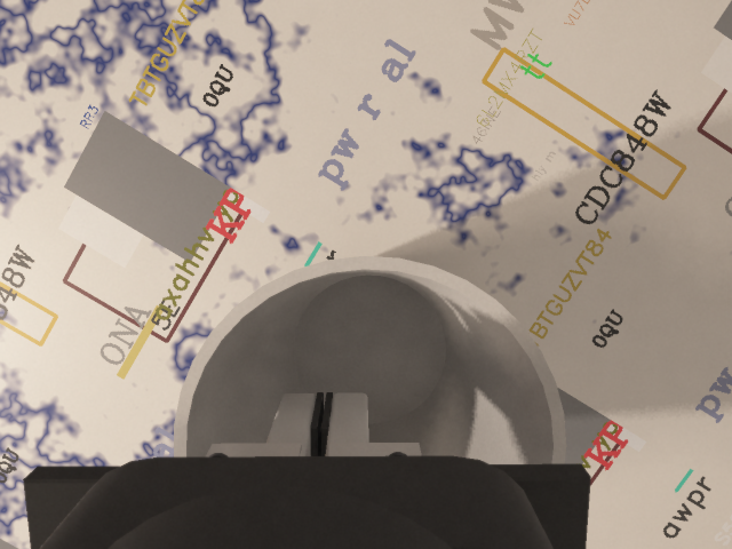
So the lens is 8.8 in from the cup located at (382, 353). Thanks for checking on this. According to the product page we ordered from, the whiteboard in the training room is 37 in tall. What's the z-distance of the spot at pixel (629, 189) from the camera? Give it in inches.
The spot at pixel (629, 189) has a depth from the camera of 8.6 in.
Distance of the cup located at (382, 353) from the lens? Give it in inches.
In camera coordinates, the cup located at (382, 353) has a depth of 8.8 in.
